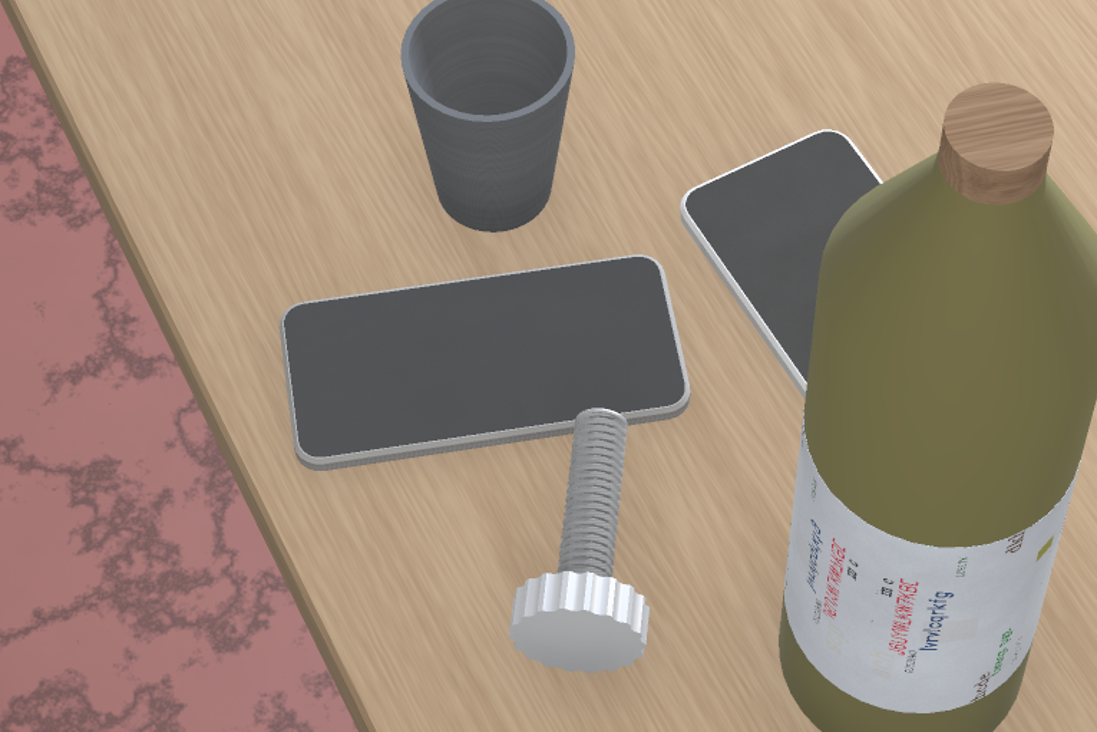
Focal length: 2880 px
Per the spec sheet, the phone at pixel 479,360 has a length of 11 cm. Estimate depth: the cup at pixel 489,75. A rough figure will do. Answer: 84 cm.
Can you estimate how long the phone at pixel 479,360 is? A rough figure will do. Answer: That's given as 11 cm.
